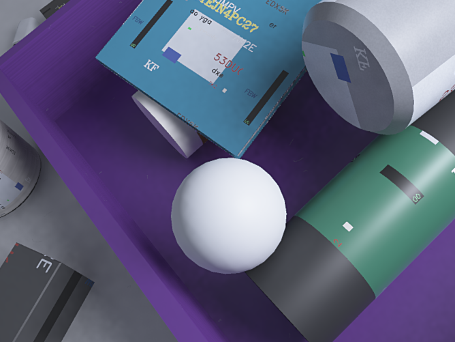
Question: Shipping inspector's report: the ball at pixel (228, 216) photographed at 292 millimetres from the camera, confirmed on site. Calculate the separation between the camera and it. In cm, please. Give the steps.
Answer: Depth: about 29.2 cm (as stated)
So the depth is 29.2 cm.
